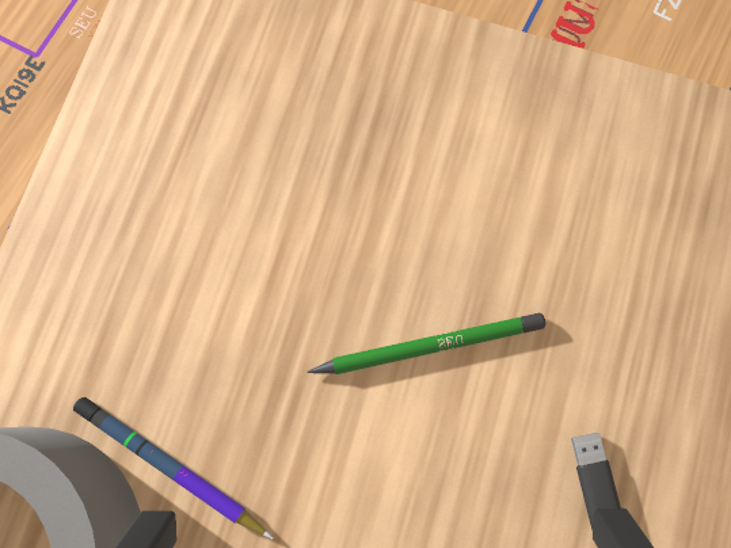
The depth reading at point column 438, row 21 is 13.4 inches.
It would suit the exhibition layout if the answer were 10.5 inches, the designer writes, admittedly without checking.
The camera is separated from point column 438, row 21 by 13.4 inches.
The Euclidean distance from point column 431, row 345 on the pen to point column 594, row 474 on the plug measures 3.5 inches.
